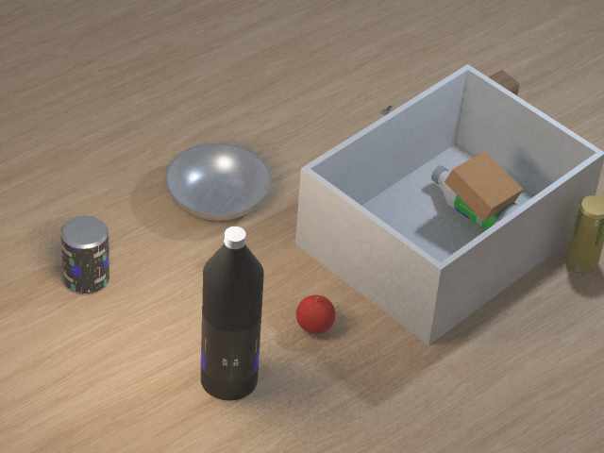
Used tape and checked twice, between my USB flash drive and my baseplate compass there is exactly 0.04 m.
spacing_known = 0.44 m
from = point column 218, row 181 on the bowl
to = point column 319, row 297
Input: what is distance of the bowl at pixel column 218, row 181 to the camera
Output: 3.72 m
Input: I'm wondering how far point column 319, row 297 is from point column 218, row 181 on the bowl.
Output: 0.44 m
